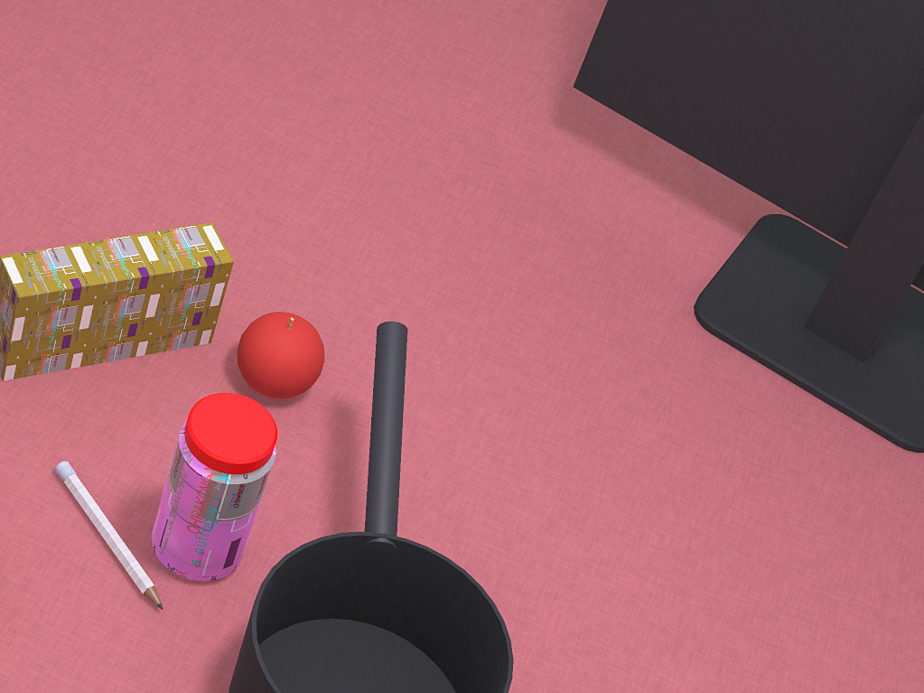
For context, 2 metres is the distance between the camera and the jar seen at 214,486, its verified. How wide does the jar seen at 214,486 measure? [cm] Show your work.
Distance = 200.0 cm (from the question)
Endpoints: (169, 472), (260, 501)
Size in pixels = sqrt((260 - 169)^2 + (501 - 472)^2) = 96 px
Focal length ≈ 2320 px
Physical size = distance * size in pixels / focal length = 200.0 * 96 / 2320 = 8.3 cm
